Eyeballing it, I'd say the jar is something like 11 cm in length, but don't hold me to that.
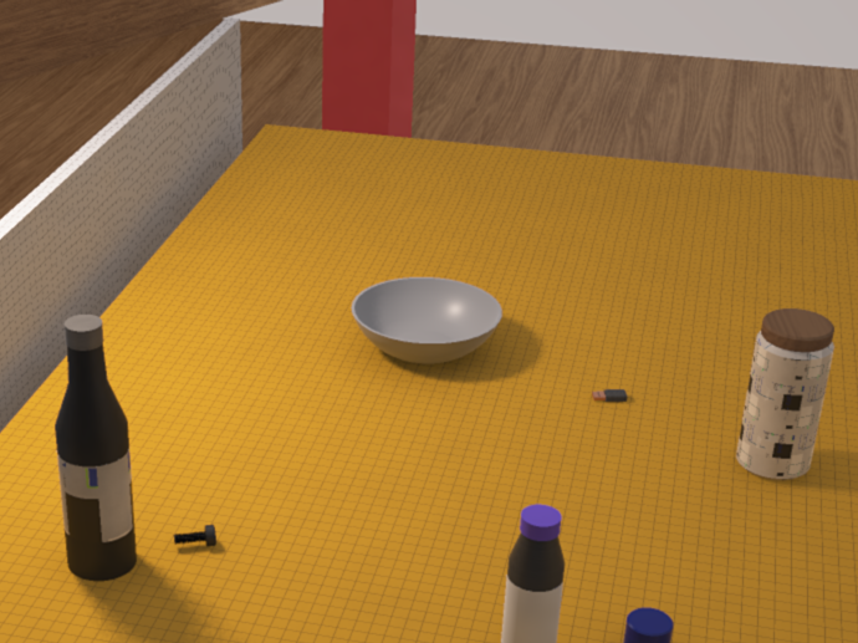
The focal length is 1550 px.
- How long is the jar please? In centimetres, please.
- 16 cm
